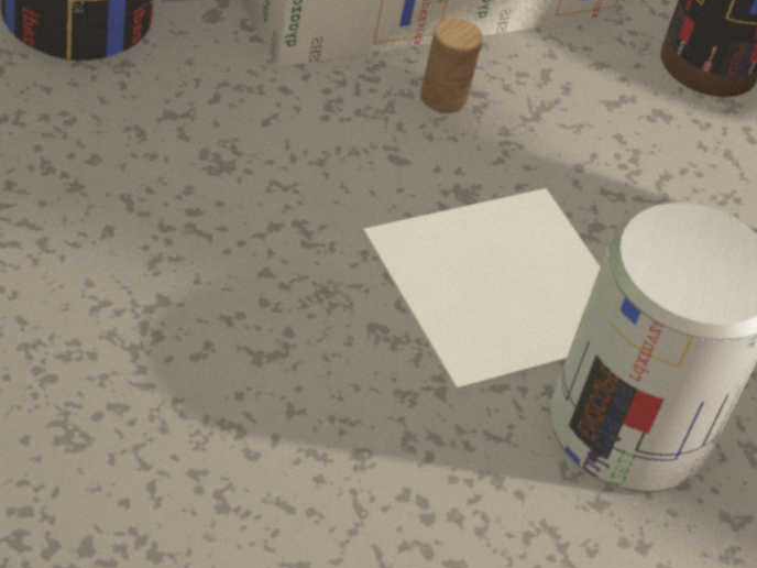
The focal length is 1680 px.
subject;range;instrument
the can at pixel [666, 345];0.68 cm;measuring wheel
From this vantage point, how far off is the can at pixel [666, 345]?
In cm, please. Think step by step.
0.68 cm can't be right, so I'll go by the picture.
Real span ≈ 7.2 cm
Endpoints: (586, 308), (743, 387)
Apparent span = √((743 - 586)² + (387 - 308)²) = 176 px
Distance from the camera = focal length × real span / apparent span = 1680 × 7.2 / 176 = 68.7 cm
